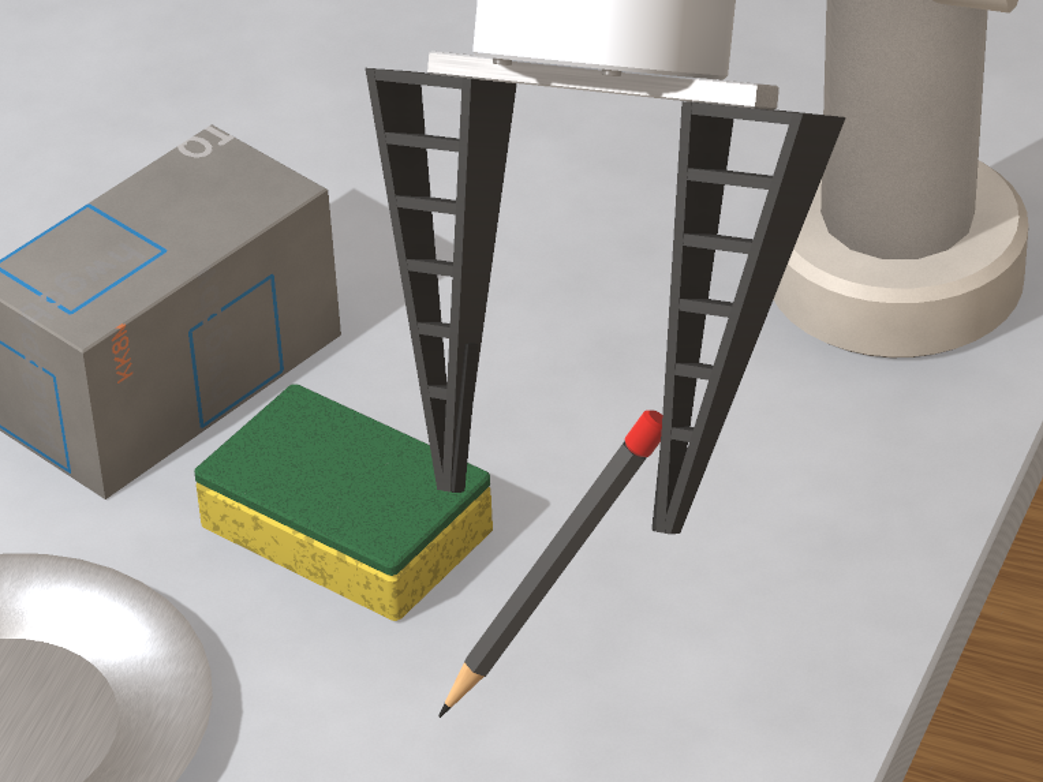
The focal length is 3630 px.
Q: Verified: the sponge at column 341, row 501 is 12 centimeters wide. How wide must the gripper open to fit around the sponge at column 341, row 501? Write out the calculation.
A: Physical size: about 12.0 cm, as given
No estimate is needed, so the answer is 12.0 cm.
